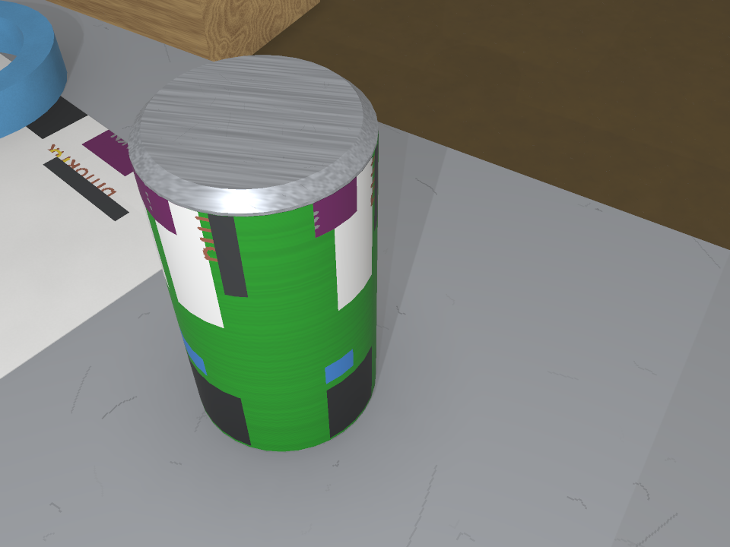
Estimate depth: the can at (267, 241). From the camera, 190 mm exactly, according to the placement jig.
190 mm
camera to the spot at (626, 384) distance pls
290 mm
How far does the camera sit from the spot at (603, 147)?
1522 mm
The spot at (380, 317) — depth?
313 mm
